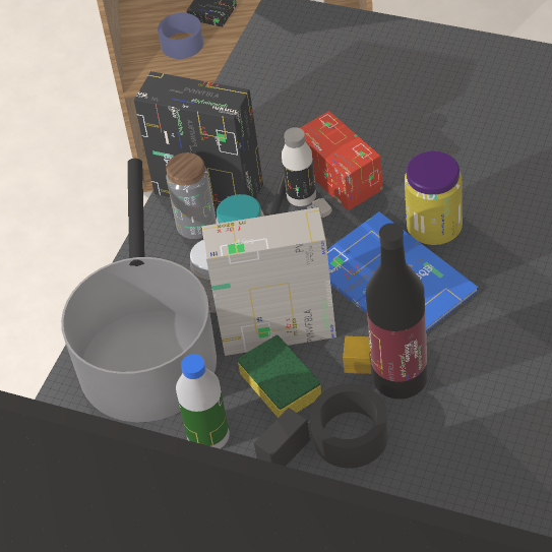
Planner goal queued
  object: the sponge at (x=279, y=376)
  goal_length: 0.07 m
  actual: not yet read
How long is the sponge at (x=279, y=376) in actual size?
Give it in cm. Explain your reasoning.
Depth ≈ 219.9 cm
Edge pixels: (254, 348), (305, 407)
Span in the image = √((305 - 254)² + (407 - 348)²) = 78 px
Focal length ≈ 1620 px
Actual span = depth · span in the image / focal length = 219.9 · 78 / 1620 = 10.6 cm
